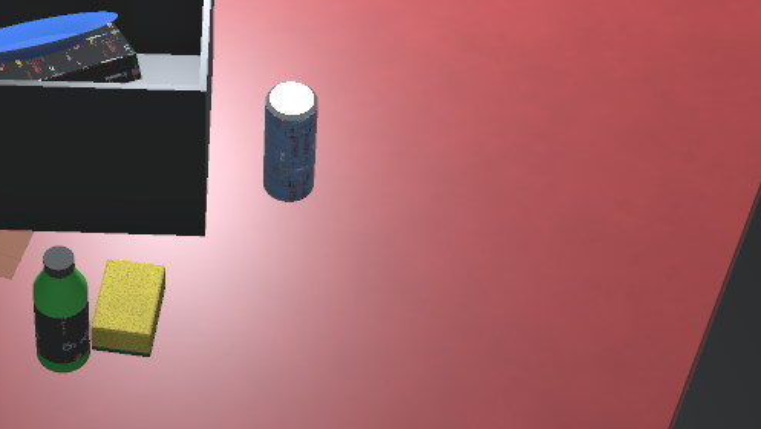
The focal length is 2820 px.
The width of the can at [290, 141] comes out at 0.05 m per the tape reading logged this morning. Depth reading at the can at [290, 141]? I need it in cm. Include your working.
Physical size = 5.0 cm (from the question)
Edges: (265, 140), (314, 142)
Size in pixels = sqrt((314 - 265)^2 + (142 - 140)^2) = 49 px
Depth = focal length * physical size / size in pixels = 2820 * 5.0 / 49 = 287.8 cm
